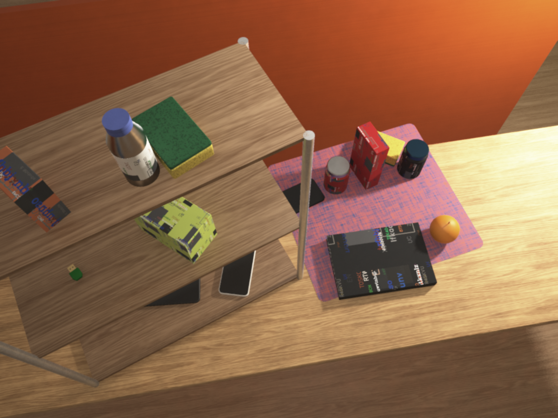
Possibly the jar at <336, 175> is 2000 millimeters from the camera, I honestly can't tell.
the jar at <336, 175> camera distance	1166 millimeters.
